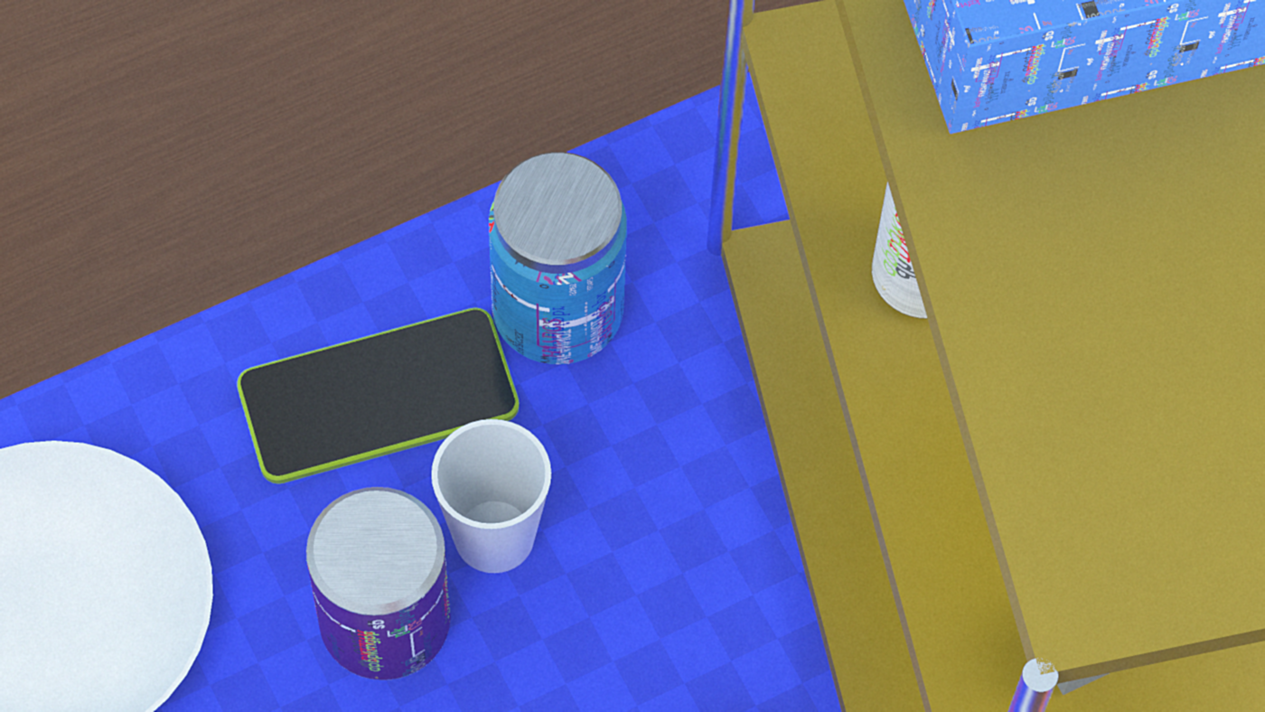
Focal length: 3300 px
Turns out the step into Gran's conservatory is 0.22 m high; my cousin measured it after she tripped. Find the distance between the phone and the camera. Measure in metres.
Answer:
1.92 m.
